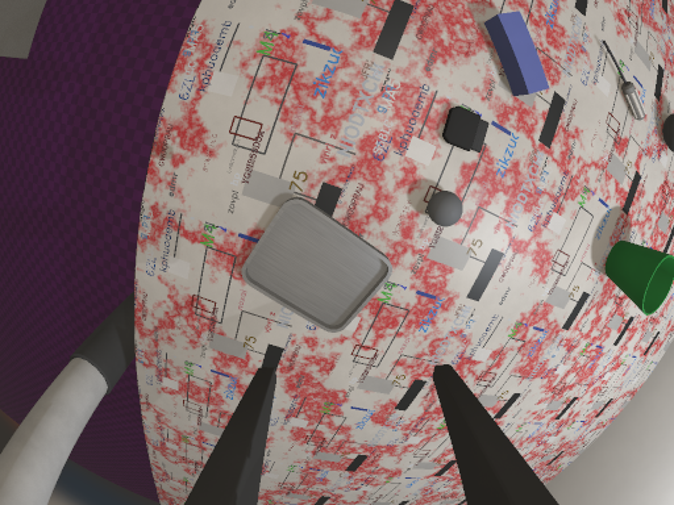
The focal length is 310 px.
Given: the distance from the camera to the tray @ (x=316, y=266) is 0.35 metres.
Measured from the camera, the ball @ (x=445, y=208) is 0.295 metres away.
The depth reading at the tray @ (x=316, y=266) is 0.35 metres.
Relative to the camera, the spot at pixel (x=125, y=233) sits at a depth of 1.384 metres.
